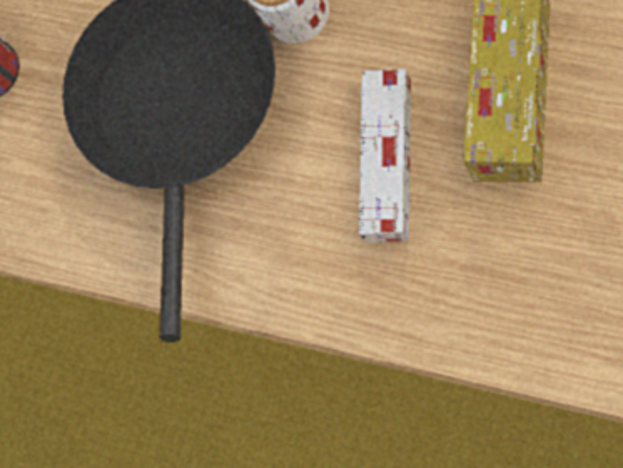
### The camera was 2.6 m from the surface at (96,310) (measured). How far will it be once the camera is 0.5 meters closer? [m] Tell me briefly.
It works out to 2.1 meters.

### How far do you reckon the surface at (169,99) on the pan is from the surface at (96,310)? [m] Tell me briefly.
0.86 meters

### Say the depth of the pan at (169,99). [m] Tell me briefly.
Depth: 1.8 meters.

